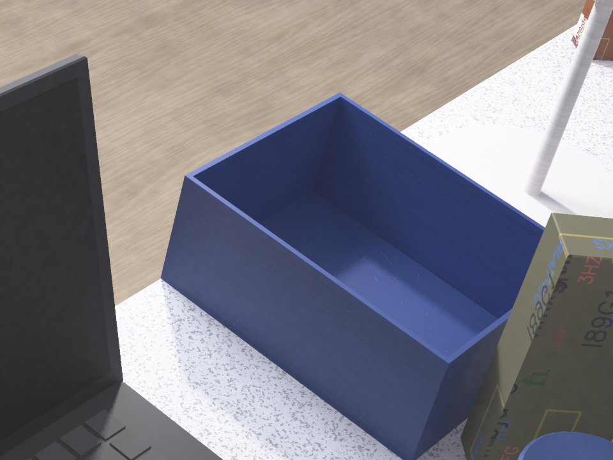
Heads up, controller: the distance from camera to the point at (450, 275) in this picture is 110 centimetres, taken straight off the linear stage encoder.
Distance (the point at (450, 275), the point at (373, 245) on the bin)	5.4 centimetres
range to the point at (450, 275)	110 centimetres
